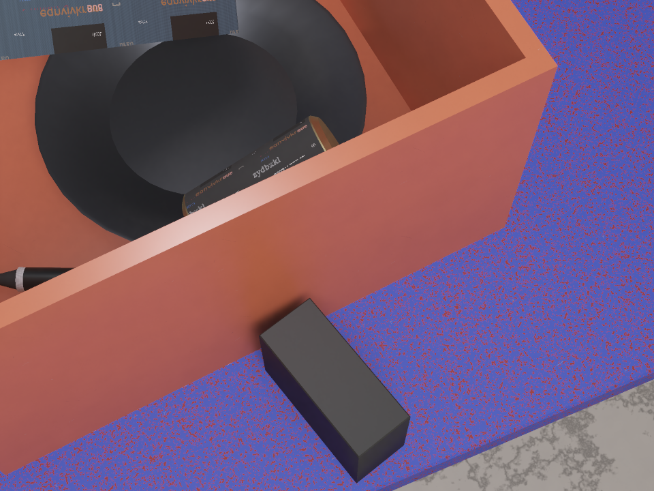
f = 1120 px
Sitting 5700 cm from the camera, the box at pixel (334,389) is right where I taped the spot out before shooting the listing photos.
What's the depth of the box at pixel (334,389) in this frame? That 5700 cm doesn't fit this picture. I'd estimate 71.4 cm.
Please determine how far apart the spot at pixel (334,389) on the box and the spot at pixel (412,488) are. 89.1 cm
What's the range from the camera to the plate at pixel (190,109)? 87.7 cm
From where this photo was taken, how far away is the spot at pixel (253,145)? 86.4 cm
